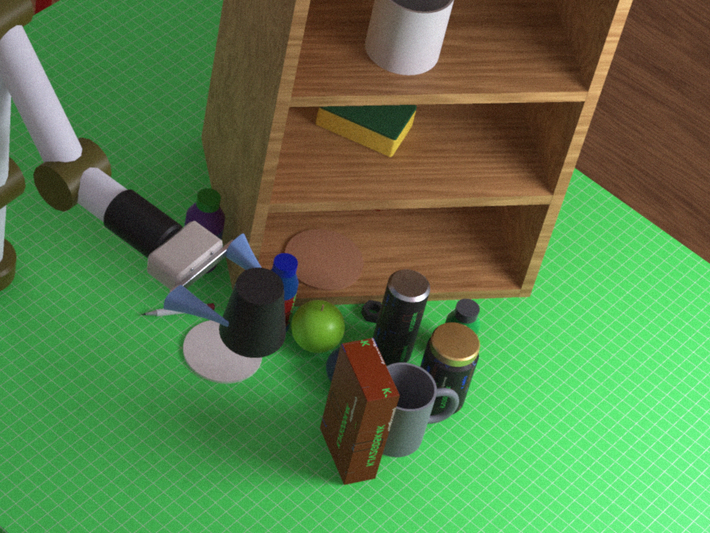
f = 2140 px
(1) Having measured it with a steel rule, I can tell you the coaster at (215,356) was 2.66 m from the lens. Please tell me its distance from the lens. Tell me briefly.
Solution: The stated value is 2.66 m.
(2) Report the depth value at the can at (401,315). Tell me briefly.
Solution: 2.62 m.
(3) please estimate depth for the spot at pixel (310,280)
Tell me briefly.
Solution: Depth: 2.75 m.
